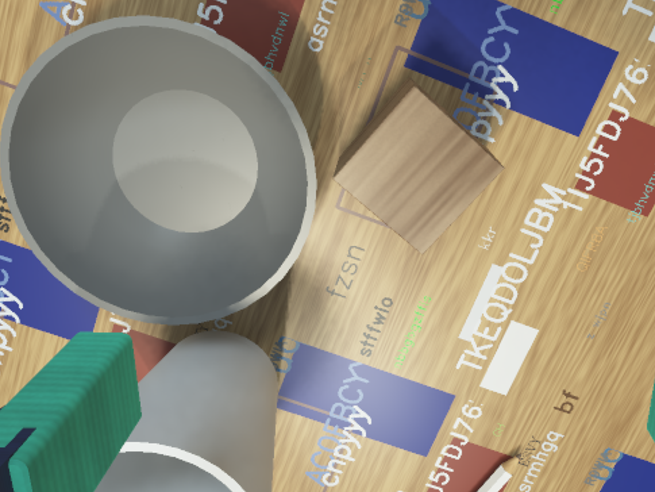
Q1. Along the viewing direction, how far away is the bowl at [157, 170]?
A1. 0.26 m

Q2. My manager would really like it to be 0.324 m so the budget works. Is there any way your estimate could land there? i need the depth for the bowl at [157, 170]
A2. 0.26 m

